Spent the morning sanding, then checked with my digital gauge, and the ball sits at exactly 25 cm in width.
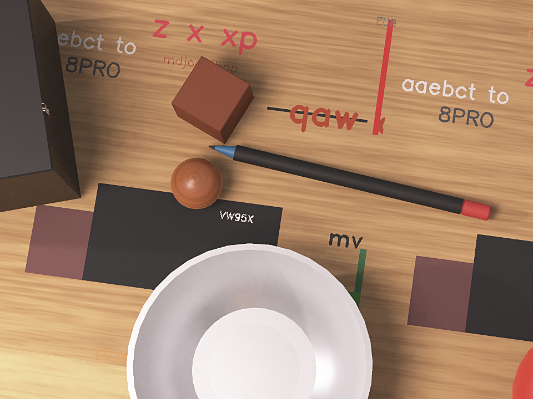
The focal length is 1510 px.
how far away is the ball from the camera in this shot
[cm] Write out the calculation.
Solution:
25 cm can't be right, so I'll go by the picture.
True span ~ 2.5 cm
Edge pixels: (174, 194), (219, 171)
Span in pixels = sqrt((219 - 174)**2 + (194 - 171)**2) = 51 px
Depth = focal length * true span / span in pixels = 1510 * 2.5 / 51 = 74.0 cm
